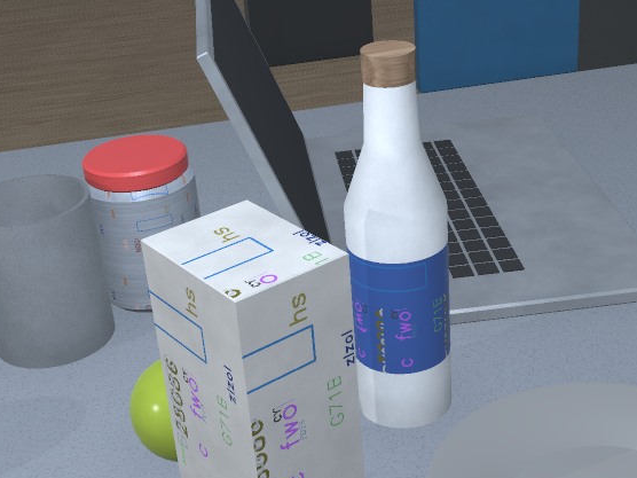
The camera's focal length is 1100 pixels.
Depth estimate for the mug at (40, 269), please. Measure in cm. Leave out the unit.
73
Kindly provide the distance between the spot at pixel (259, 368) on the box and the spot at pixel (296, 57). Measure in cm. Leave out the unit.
308.7
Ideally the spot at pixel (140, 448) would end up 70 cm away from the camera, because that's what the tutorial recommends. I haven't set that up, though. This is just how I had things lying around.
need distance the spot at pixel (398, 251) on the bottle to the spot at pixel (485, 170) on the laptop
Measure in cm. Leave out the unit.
38.2
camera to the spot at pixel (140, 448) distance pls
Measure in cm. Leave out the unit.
67.4
